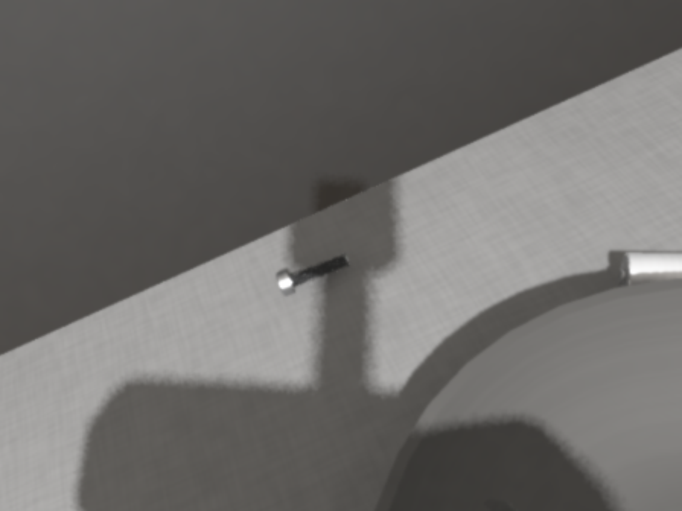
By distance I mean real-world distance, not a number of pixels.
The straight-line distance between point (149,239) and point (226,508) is 21.2 inches.
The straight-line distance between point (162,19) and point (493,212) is 15.4 inches.
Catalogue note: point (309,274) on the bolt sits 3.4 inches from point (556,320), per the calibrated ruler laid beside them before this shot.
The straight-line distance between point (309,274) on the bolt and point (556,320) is 3.4 inches.
